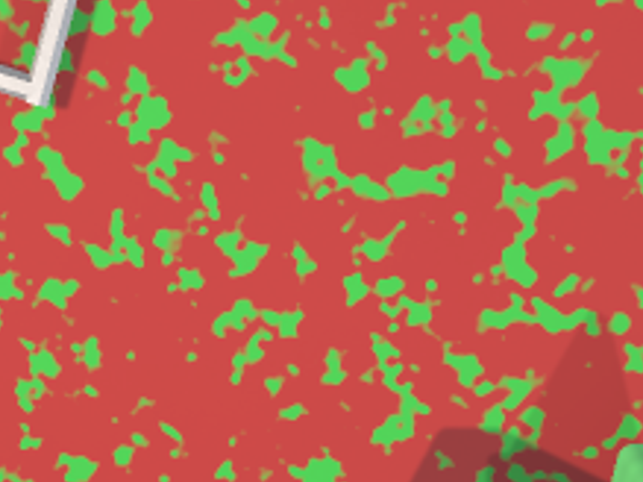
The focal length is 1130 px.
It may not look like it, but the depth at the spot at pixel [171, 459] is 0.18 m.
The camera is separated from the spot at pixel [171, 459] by 0.18 m.
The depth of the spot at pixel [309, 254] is 0.173 m.
